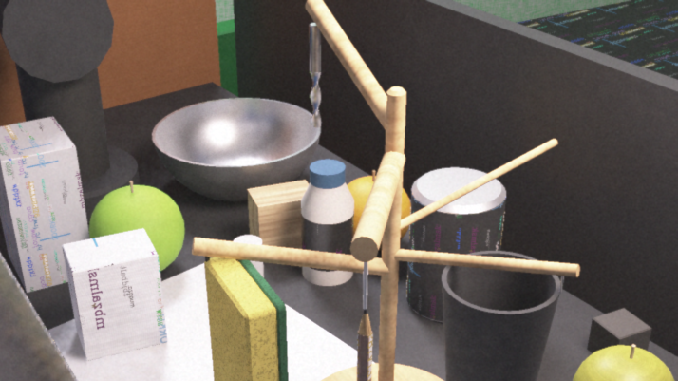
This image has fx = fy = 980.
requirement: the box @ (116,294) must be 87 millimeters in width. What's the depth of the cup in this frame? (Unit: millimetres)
572
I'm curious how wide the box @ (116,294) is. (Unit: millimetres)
67
